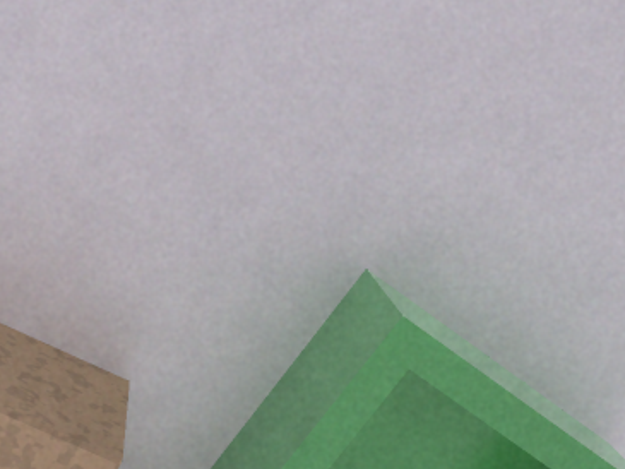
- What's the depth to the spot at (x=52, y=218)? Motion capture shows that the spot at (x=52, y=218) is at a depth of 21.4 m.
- That 21.4 m doesn't fit this picture. I'd estimate 21.4 cm.
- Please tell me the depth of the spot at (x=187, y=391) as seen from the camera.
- 22.6 cm
